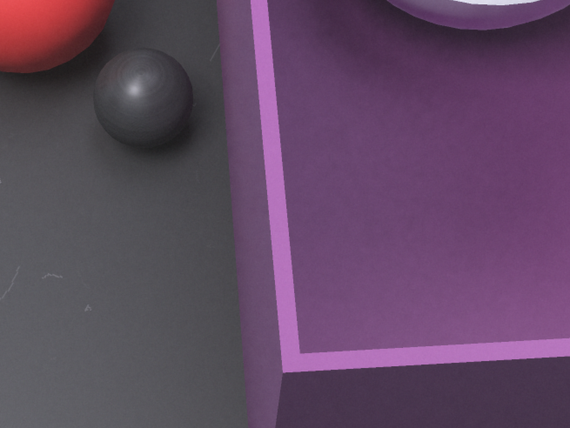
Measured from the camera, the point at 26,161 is 0.613 m away.
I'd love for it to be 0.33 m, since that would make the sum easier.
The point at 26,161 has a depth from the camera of 0.613 m.
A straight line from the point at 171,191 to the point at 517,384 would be 0.268 m long.
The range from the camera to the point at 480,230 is 0.605 m.
